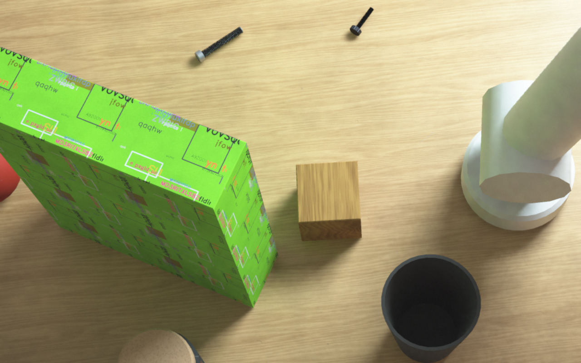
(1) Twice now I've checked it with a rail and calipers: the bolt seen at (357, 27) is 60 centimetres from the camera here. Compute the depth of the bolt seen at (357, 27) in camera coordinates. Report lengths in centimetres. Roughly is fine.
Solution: 60
